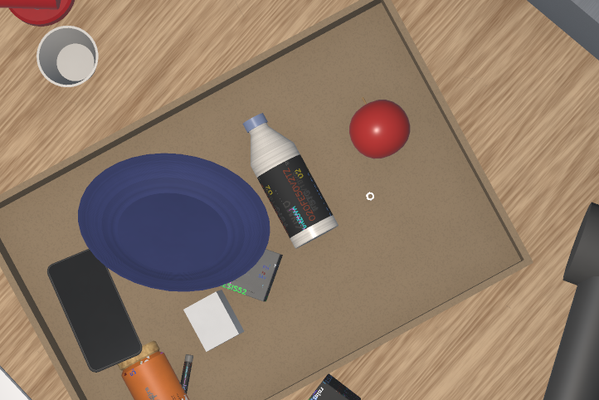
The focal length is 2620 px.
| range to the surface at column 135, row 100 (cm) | 343 |
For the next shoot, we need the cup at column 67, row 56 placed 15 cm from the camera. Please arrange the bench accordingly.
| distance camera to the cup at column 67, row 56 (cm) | 343 |
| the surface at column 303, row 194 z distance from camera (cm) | 335 |
